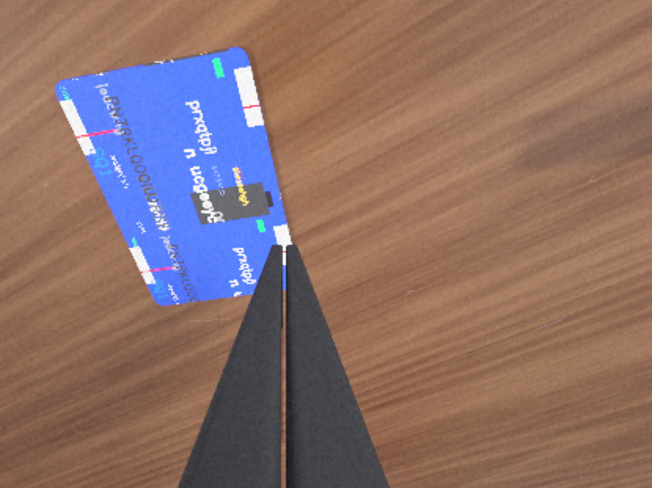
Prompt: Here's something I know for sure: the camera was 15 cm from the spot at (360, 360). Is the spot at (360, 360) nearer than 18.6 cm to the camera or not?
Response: Yes.

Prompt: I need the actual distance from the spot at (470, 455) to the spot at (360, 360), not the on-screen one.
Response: 7 cm.

